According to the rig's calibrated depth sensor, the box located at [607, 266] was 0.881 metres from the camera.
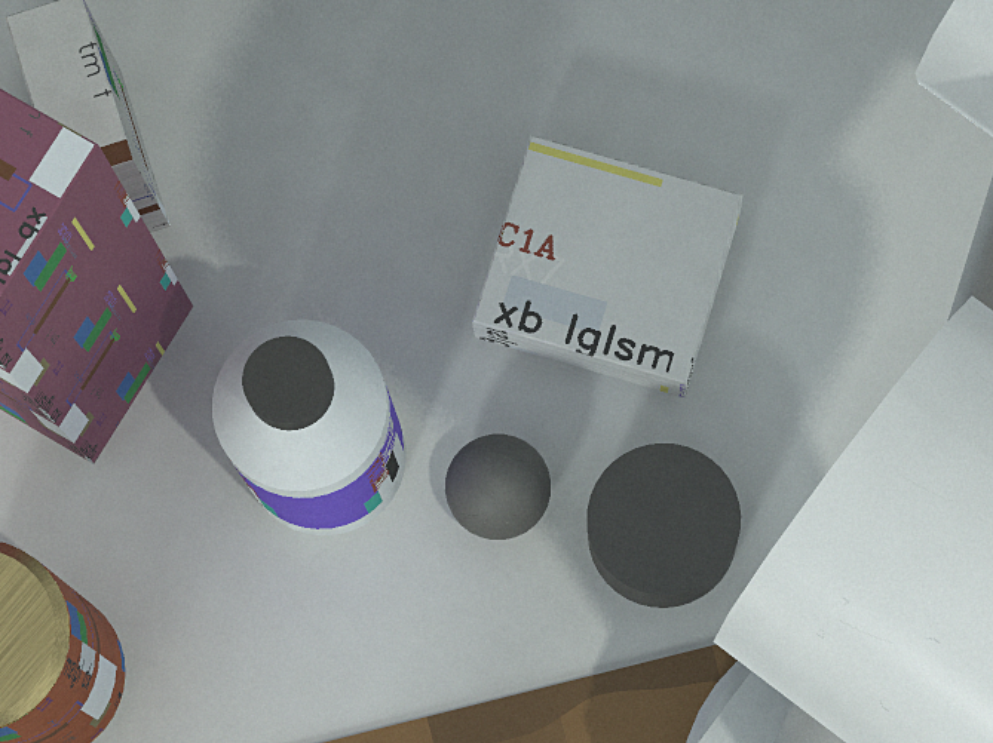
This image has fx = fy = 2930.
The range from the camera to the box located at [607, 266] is 0.881 metres.
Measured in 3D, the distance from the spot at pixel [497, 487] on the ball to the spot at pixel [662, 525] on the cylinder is 0.05 metres.
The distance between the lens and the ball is 0.858 metres.
